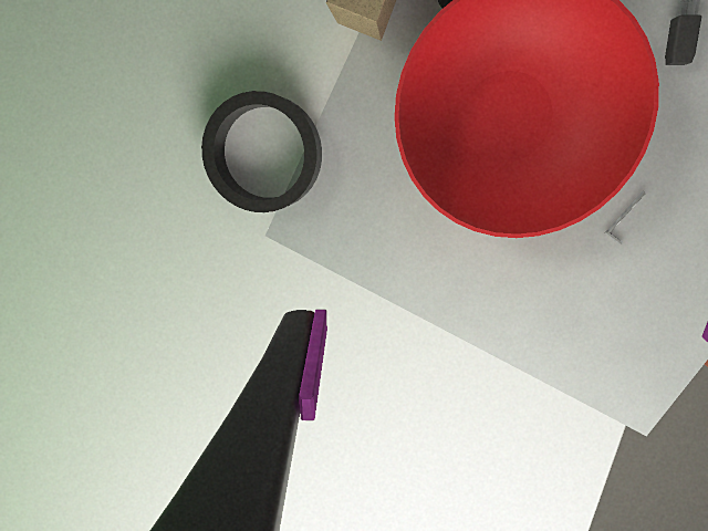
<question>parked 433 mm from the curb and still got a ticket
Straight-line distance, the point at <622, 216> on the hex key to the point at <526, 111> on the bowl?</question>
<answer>116 mm.</answer>
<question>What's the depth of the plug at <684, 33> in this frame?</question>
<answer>345 mm.</answer>
